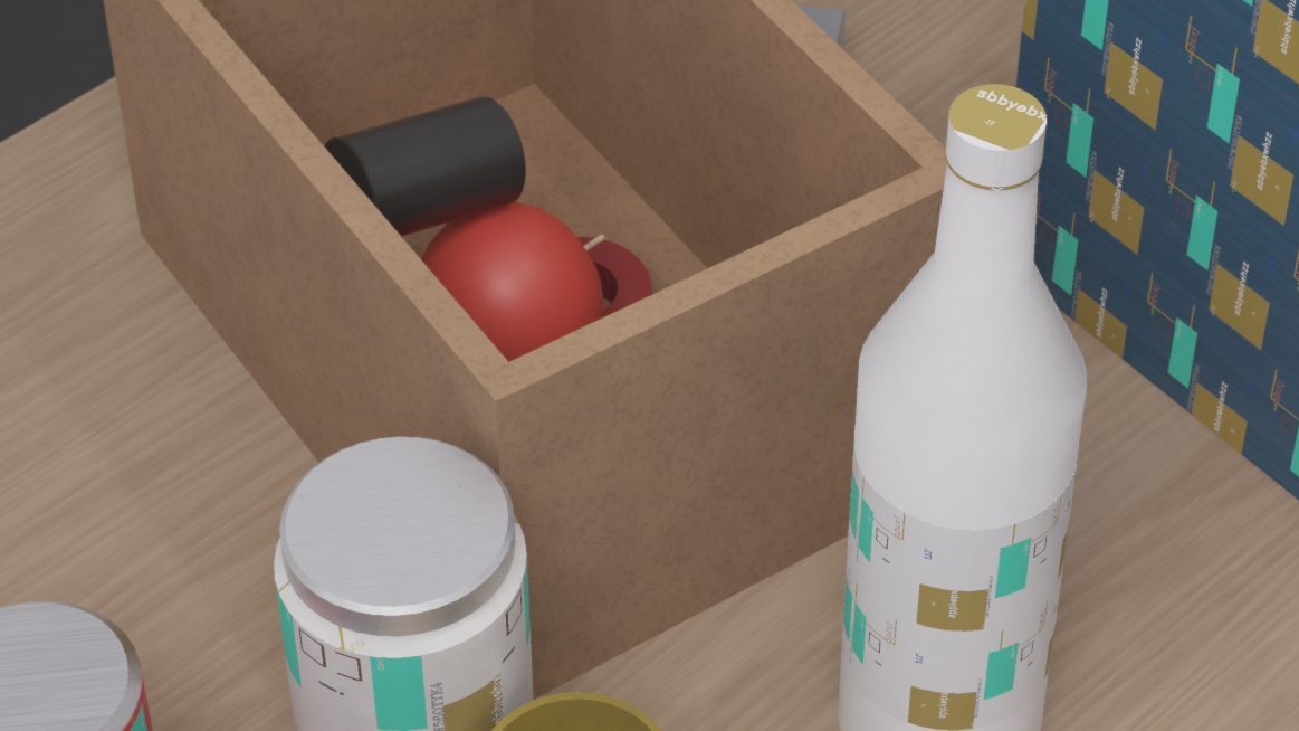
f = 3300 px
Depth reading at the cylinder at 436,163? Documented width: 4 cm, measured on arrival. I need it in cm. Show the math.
Real span ≈ 4.0 cm (given)
Edges: (414, 115), (445, 223)
Span in pixels = sqrt((445 - 414)^2 + (223 - 115)^2) = 112 px
Depth = focal length * real span / span in pixels = 3300 * 4.0 / 112 = 117.9 cm
